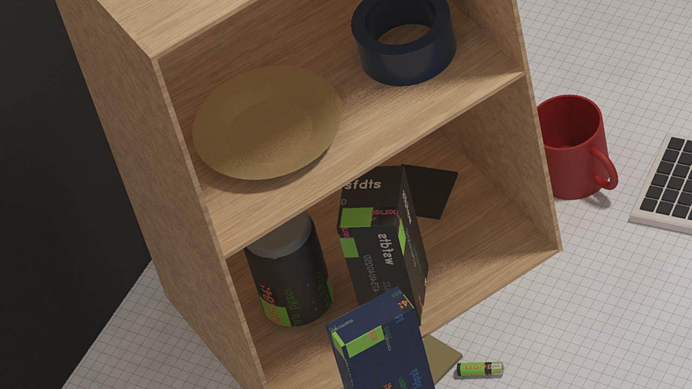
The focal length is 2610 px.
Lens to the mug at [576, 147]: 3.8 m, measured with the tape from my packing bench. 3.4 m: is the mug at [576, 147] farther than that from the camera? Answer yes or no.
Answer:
Yes
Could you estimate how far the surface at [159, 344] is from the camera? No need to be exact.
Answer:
~3.8 m
